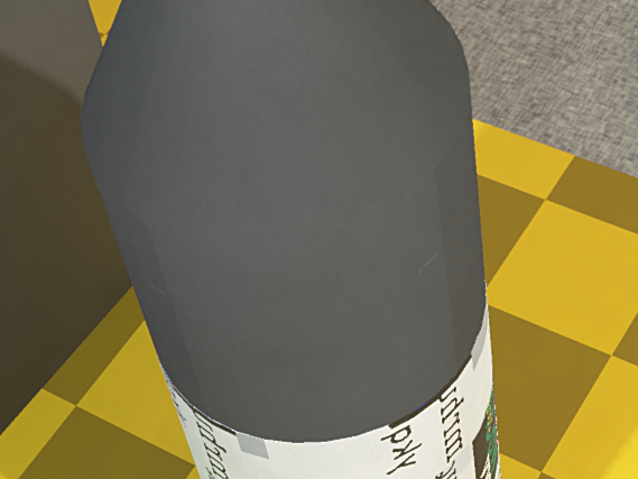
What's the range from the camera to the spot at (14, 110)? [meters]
0.536 meters
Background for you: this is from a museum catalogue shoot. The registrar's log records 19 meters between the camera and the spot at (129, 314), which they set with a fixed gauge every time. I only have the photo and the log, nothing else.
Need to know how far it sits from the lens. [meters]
Roughly 0.63 meters. The 19 meters figure must have the wrong number or unit.
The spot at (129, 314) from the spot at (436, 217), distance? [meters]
0.29 meters
